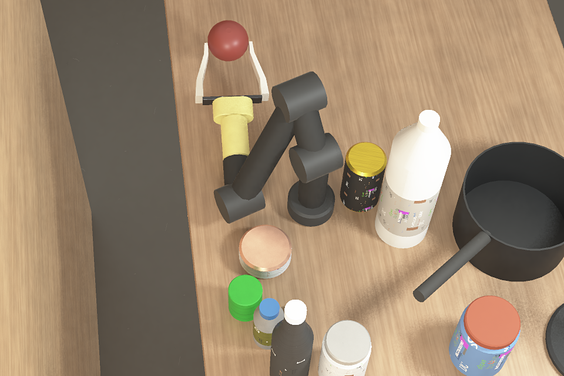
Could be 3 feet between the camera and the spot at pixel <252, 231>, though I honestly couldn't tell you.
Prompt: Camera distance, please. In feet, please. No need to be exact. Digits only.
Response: 6

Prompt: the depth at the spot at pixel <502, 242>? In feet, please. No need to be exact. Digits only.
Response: 5

